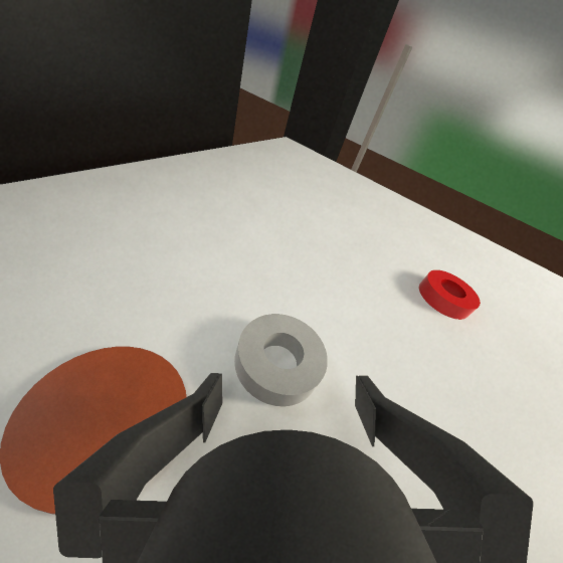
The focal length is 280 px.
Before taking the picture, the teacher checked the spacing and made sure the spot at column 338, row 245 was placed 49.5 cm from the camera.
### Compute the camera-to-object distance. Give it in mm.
The answer is 495 mm.

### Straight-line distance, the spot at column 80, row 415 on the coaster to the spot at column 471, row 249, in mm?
It comes to 735 mm.

